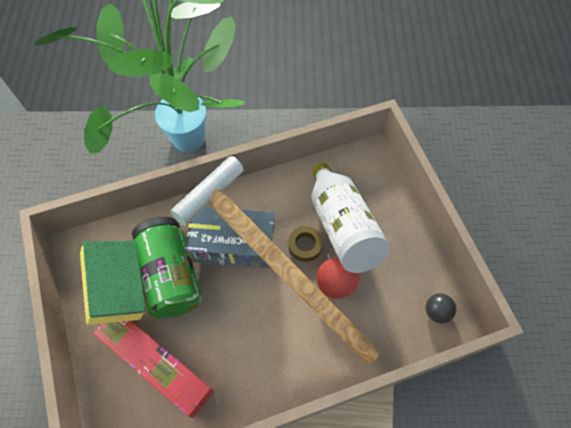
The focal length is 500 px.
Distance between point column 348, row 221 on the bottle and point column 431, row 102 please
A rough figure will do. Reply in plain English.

Measured point to point, point column 348, row 221 on the bottle and point column 431, row 102 are 125 centimetres apart.

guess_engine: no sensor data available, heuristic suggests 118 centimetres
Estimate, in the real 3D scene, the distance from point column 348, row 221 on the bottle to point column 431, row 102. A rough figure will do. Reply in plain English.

The straight-line distance between point column 348, row 221 on the bottle and point column 431, row 102 is 125 centimetres.

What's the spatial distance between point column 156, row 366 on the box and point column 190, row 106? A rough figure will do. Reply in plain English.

The straight-line distance between point column 156, row 366 on the box and point column 190, row 106 is 36 centimetres.

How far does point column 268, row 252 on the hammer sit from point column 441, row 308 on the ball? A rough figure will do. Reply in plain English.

Taking depth into account, point column 441, row 308 on the ball and point column 268, row 252 on the hammer are 25 centimetres apart.

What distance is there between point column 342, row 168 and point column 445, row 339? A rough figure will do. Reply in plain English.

The direct distance between point column 342, row 168 and point column 445, row 339 works out to 32 centimetres.

